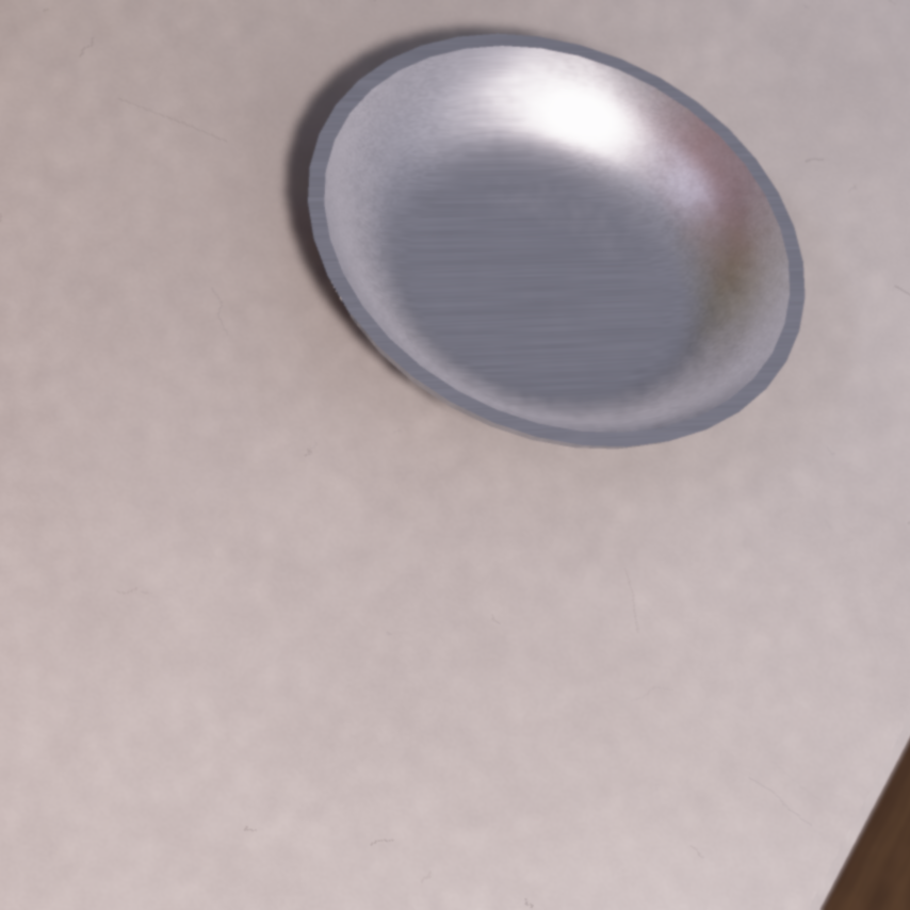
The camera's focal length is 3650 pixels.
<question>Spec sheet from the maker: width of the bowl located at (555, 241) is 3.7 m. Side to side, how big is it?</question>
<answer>About 3.7 inches, going by the photo. Is 3.7 m a typo?</answer>
